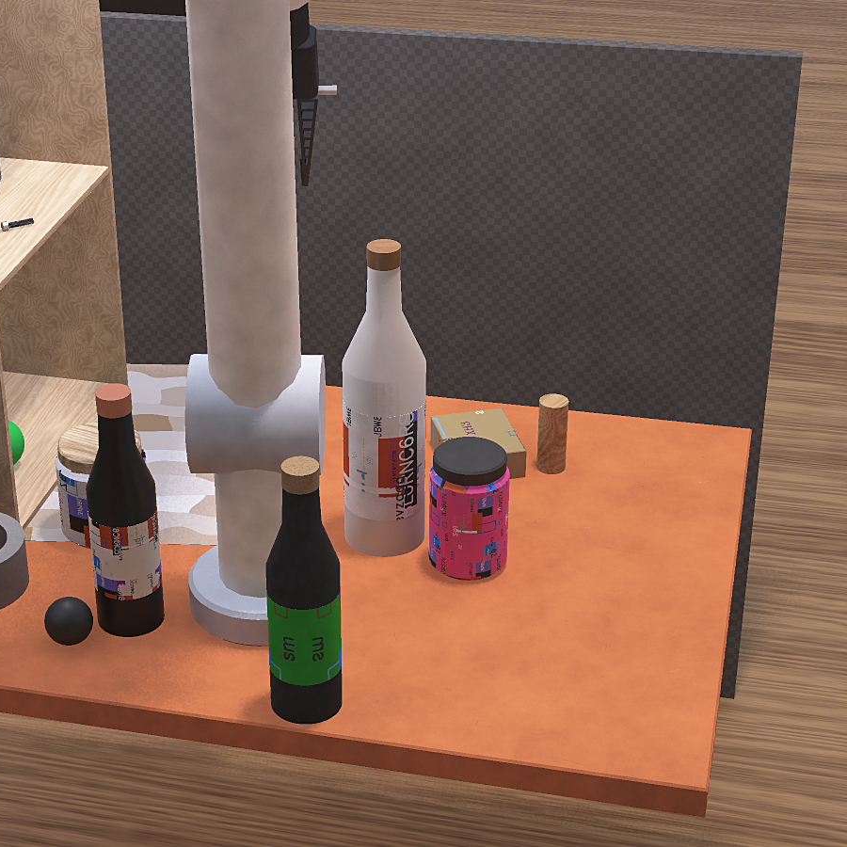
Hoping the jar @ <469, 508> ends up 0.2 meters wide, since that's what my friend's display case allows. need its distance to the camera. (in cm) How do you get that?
Actual size ≈ 7.0 cm
Endpoints: (429, 508), (507, 508)
Apparent size = 507 − 429 = 78 px
Focal length ≈ 1970 px
Depth = focal length × actual size / apparent size = 1970 × 7.0 / 78 = 176.8 cm
